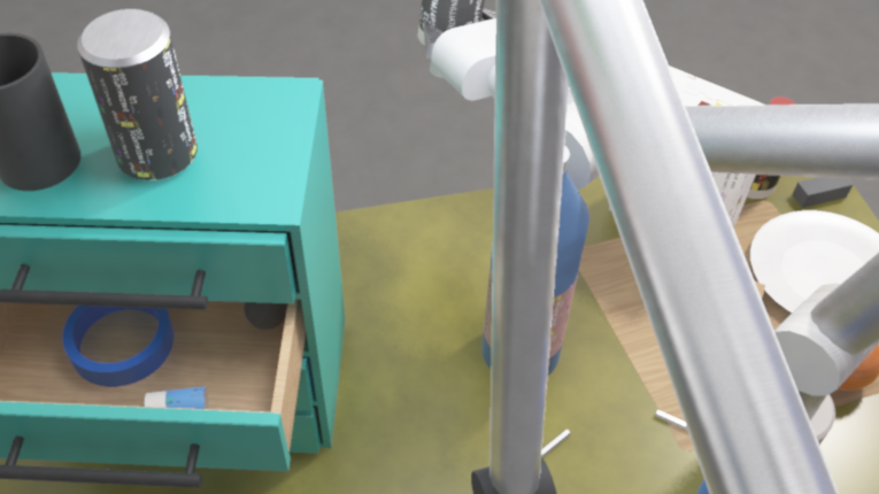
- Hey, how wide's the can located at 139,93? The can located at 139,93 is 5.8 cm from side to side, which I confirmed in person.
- 5.8 cm.
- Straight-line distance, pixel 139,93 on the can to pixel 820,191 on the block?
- 81.1 cm.
